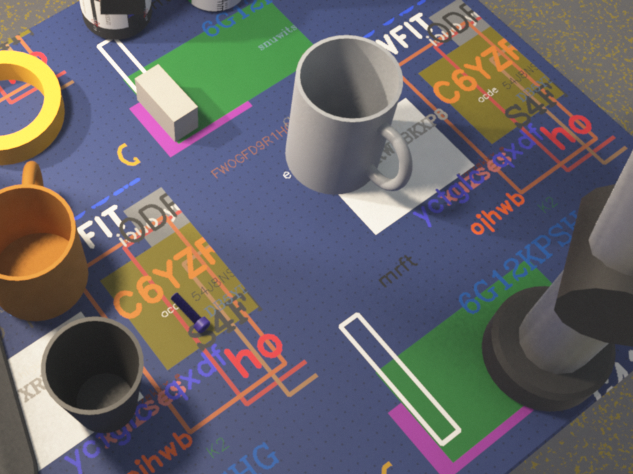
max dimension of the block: 64 millimetres
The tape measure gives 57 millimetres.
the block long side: 57 millimetres
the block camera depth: 686 millimetres
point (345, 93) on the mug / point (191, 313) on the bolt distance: 202 millimetres
